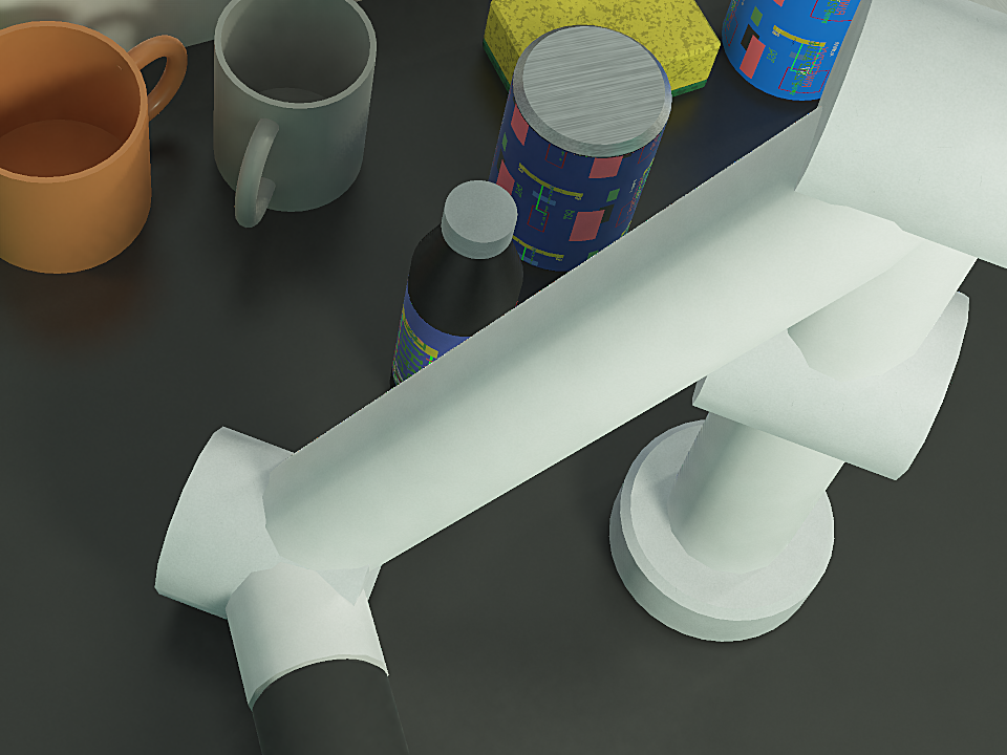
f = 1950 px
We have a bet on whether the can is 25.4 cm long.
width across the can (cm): 7.2
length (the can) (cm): 12.5
